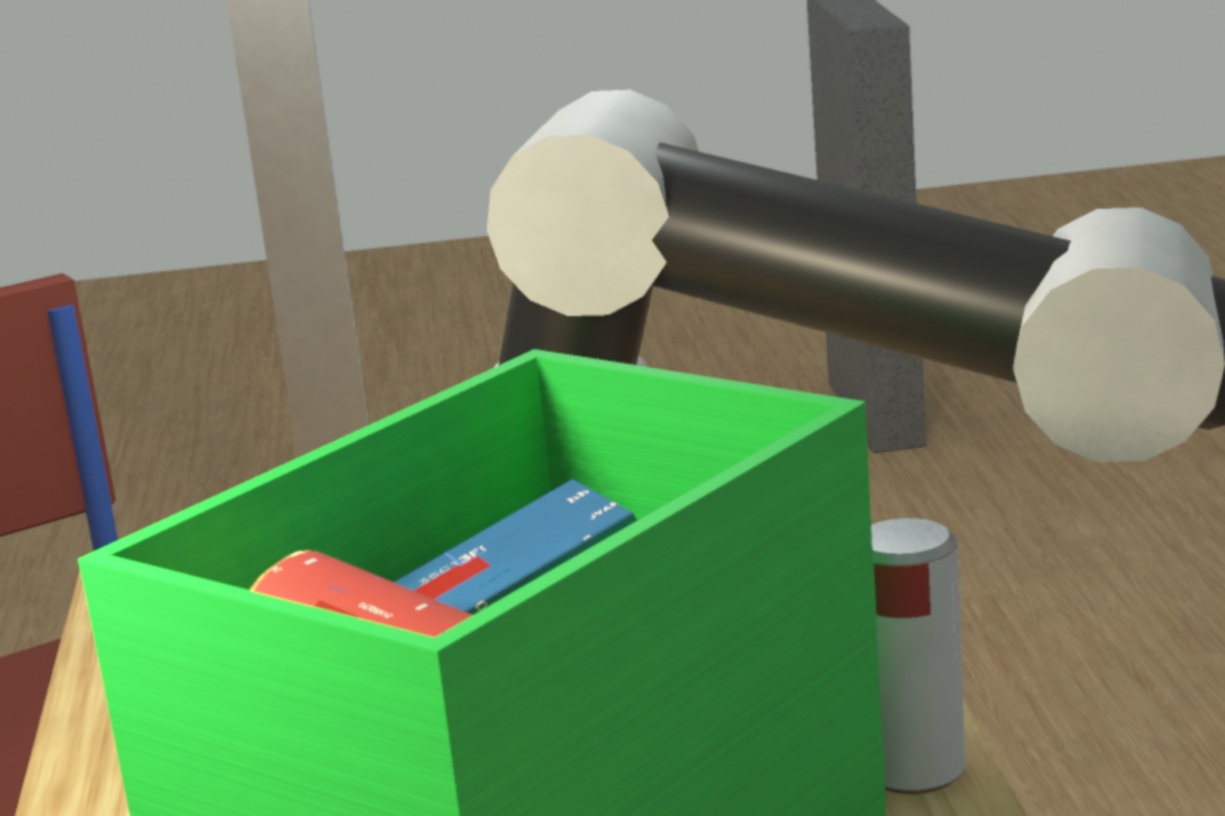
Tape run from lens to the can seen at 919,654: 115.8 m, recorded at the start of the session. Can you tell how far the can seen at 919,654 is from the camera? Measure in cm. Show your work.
115.8 m can't be right, so I'll go by the picture.
Real size ≈ 4.3 cm
Endpoints: (878, 657), (961, 653)
Size in pixels = √((961 − 878)² + (657 − 653)²) = 83 px
Focal length ≈ 2320 px
Depth = focal length × real size ÷ size in pixels = 2320 × 4.3 ÷ 83 = 120.2 cm
